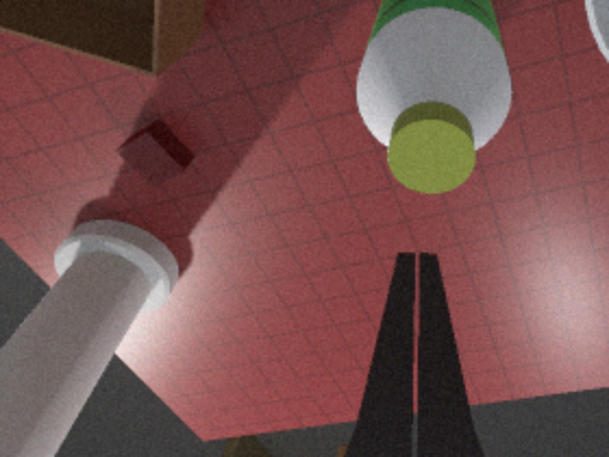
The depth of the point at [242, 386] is 57.4cm.
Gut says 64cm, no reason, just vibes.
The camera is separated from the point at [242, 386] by 57.4cm.
